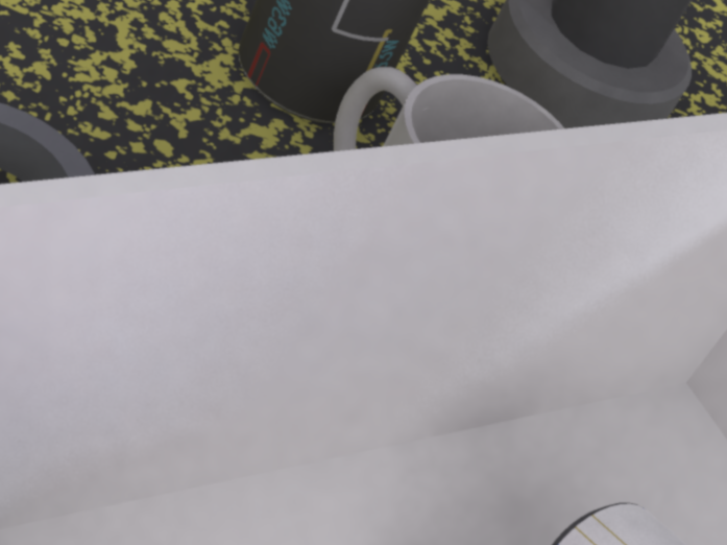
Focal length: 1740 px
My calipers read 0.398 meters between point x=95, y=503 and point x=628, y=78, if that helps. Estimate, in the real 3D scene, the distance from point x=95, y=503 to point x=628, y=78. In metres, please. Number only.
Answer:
0.398
